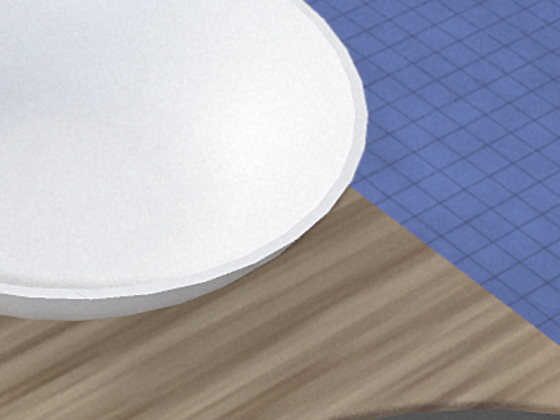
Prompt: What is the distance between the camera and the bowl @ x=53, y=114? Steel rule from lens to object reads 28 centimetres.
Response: 28 centimetres

